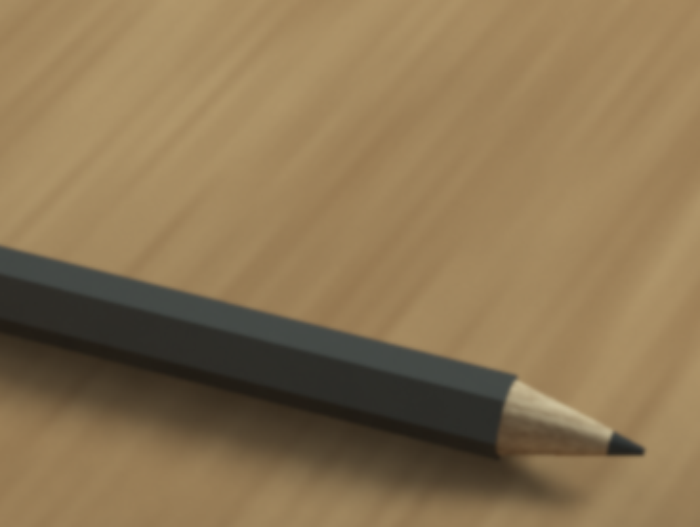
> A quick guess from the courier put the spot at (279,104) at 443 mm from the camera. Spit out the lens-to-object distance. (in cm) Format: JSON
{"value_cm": 50.6}
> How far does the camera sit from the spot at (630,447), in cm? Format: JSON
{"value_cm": 44.7}
